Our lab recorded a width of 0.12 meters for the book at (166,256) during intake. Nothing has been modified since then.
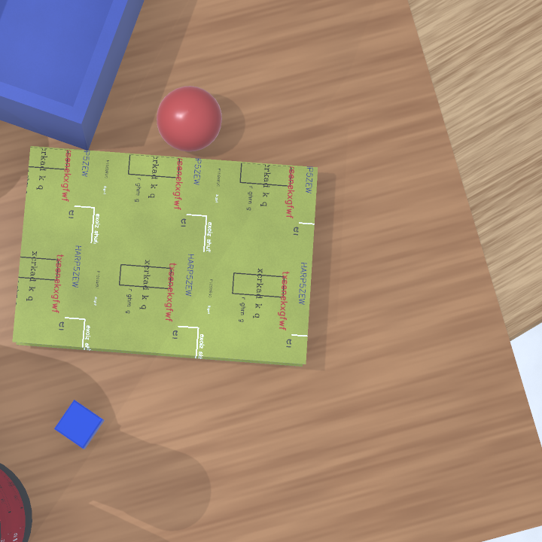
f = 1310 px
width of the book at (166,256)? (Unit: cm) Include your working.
Physical size ≈ 12.0 cm, as given
No estimate is needed, so the answer is 12.0 cm.
